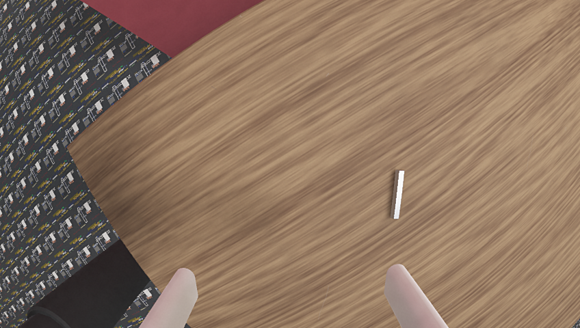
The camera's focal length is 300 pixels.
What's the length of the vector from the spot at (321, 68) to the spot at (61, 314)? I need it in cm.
~35.4 cm.

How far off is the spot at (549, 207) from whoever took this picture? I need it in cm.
~24.7 cm.

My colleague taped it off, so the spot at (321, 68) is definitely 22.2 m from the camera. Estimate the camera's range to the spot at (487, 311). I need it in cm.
~25.8 cm.

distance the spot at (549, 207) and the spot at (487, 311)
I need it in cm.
~13.7 cm.

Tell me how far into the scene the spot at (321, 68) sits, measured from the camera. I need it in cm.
I think there's been a mix-up: it looks like 22.2 cm, not 22.2 m.

